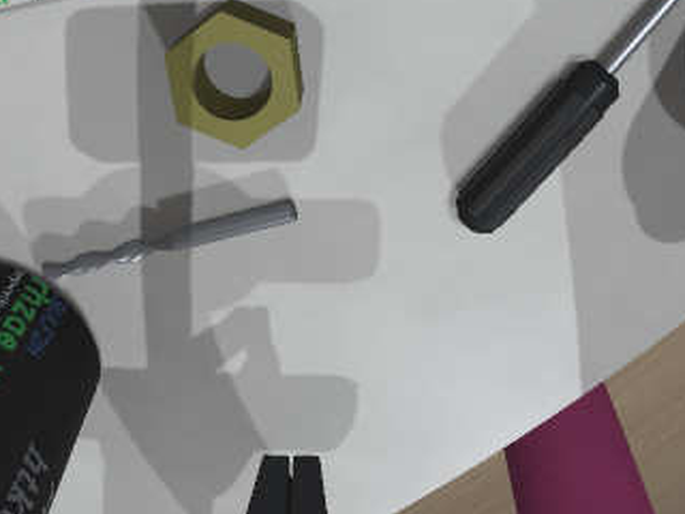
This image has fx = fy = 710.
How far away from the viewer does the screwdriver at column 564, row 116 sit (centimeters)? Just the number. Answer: 17.7
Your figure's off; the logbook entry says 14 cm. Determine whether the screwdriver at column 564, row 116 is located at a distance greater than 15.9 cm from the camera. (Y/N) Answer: N.
